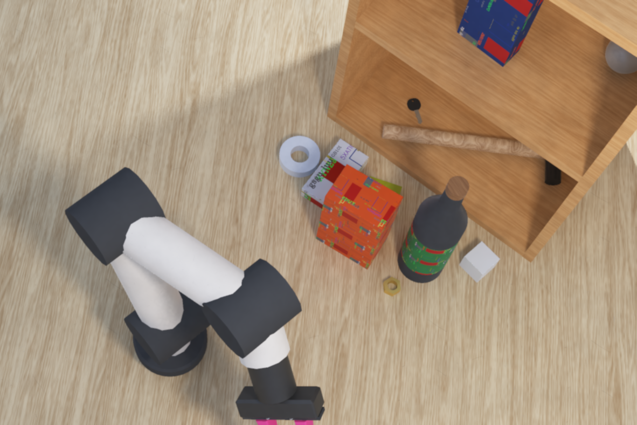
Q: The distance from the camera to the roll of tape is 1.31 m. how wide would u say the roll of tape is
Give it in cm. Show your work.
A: Depth = 131.0 cm, as given
Edge pixels: (279, 156), (319, 156)
Apparent size = 319 - 279 = 40 px
Focal length ~ 1030 px
True size = depth * apparent size / focal length = 131.0 * 40 / 1030 = 5.1 cm
